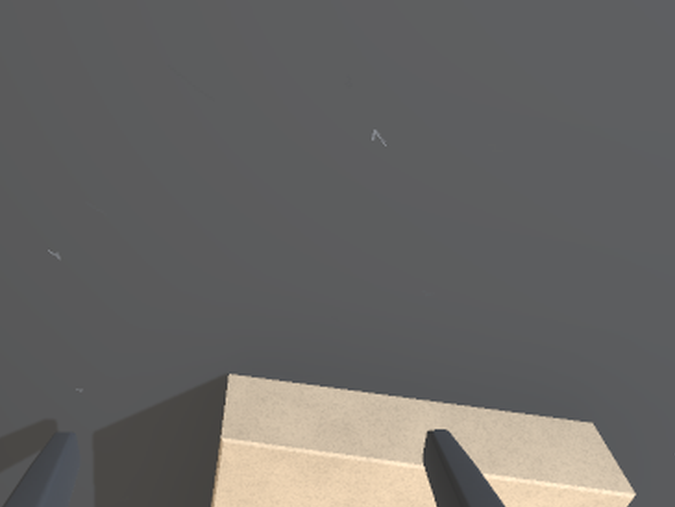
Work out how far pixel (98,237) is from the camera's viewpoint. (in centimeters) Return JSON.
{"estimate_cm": 15.8}
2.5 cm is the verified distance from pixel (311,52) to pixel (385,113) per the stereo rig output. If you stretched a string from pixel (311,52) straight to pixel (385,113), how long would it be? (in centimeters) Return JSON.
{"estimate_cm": 2.5}
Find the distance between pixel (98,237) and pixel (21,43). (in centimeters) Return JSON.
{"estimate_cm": 5.8}
